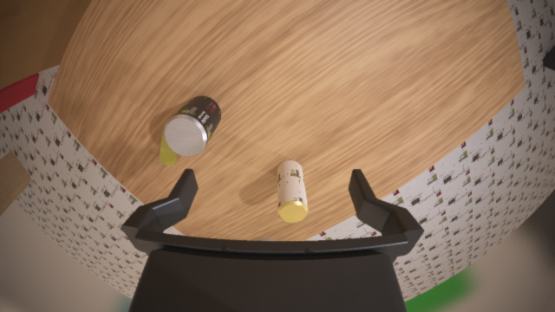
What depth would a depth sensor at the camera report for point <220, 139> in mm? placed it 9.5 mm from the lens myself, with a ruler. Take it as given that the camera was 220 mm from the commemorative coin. That 9.5 mm doesn't fit this picture. I'd estimate 449 mm.
